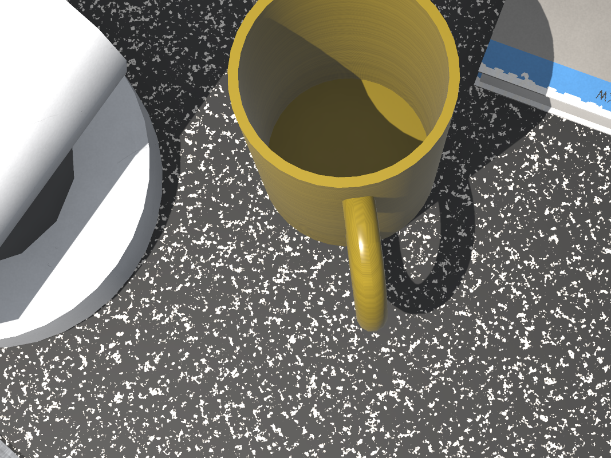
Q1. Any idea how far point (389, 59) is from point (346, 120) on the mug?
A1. roughly 40 mm

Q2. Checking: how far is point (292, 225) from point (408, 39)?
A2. Somewhere around 93 mm.

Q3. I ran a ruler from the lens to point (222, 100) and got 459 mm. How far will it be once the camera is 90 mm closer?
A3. That would be 369 mm.

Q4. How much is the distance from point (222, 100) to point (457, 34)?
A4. Straight line: 93 mm.

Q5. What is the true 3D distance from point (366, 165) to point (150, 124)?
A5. It comes to 82 mm.

